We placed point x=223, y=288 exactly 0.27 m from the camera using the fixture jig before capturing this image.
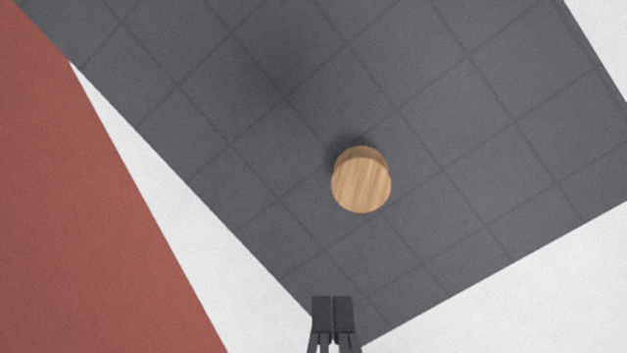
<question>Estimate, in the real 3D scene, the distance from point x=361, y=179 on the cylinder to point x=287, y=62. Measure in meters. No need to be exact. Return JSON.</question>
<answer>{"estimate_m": 0.08}</answer>
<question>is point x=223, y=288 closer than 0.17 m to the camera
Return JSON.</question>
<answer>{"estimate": false}</answer>
